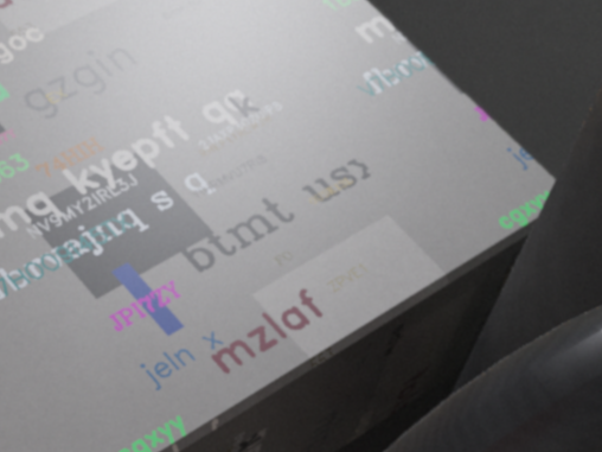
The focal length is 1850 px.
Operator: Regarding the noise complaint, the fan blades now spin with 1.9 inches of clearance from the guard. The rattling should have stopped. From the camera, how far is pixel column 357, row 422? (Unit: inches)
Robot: 8.4 inches
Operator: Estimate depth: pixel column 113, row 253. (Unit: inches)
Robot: 7.5 inches
